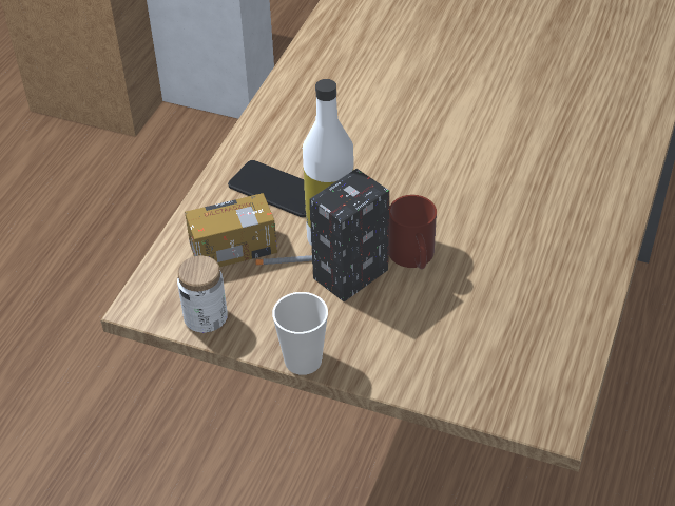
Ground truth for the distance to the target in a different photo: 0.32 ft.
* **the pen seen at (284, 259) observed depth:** 6 ft
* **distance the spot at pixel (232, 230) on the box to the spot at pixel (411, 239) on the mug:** 0.9 ft
